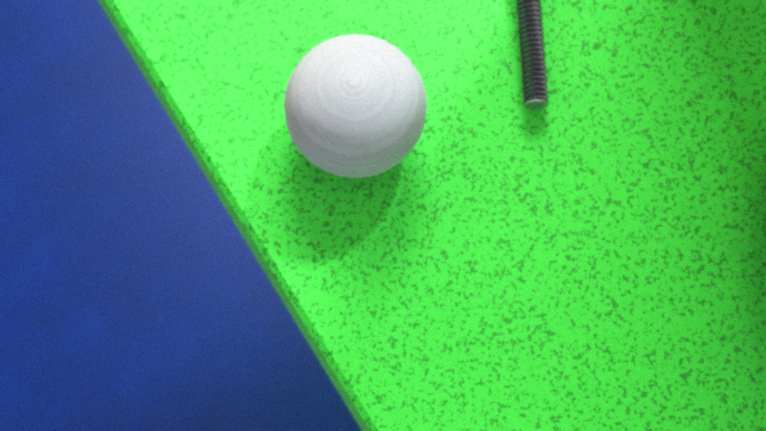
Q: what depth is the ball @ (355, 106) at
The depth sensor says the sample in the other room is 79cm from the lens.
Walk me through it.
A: Physical size ≈ 4.2 cm
Endpoints: (305, 55), (405, 156)
Size in pixels = √((405 - 305)² + (156 - 55)²) = 142 px
Focal length ≈ 1810 px
Distance = focal length × physical size / size in pixels = 1810 × 4.2 / 142 = 53.5 cm
